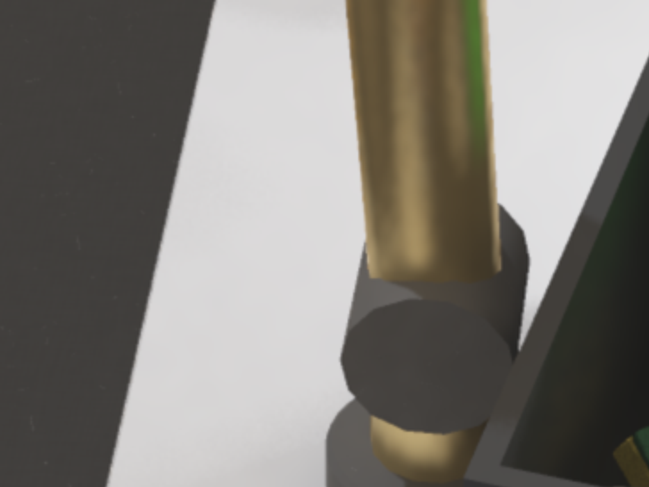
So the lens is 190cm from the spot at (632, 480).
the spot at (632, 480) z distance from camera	190cm
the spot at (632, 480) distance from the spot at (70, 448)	152cm
